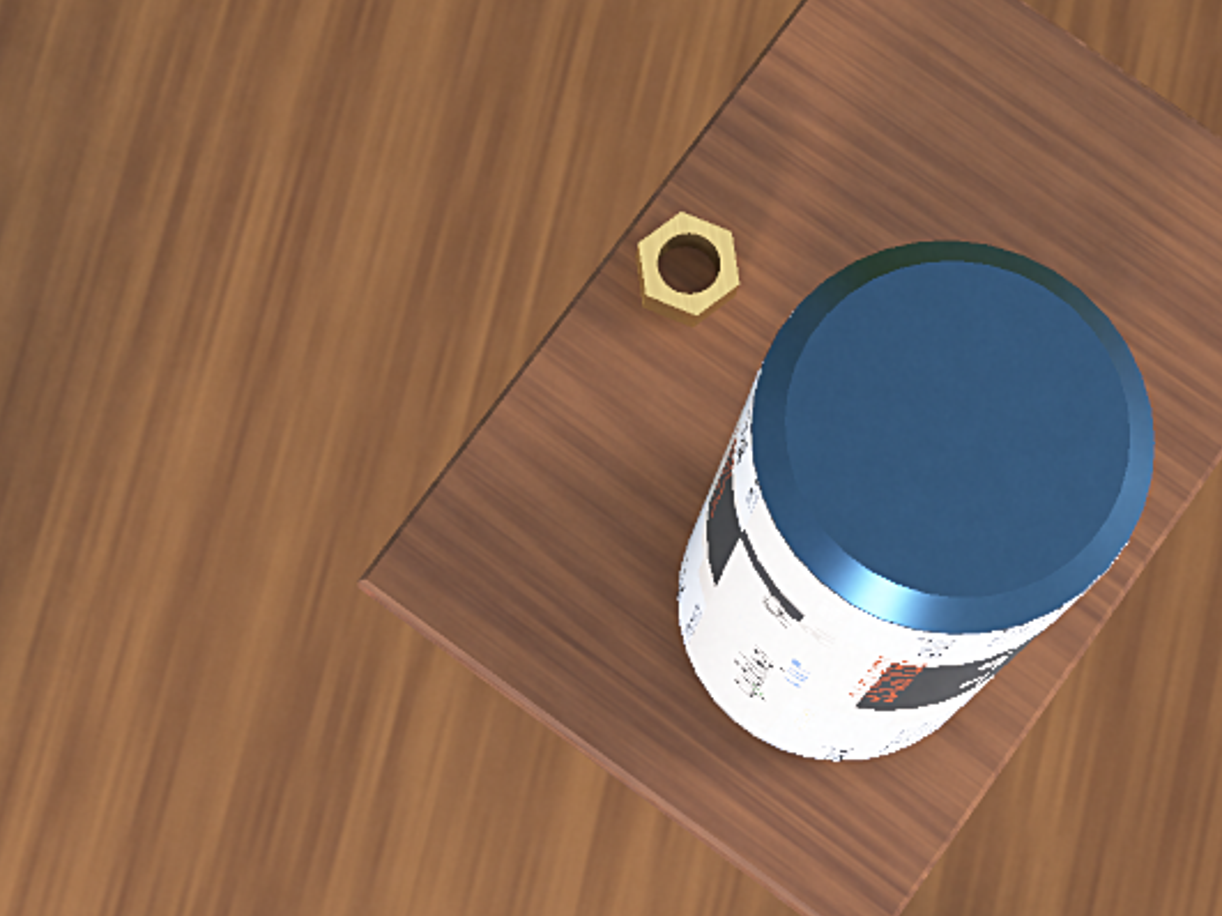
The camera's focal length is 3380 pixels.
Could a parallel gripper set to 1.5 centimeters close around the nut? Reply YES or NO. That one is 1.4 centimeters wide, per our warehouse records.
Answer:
YES
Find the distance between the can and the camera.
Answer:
about 34 centimeters
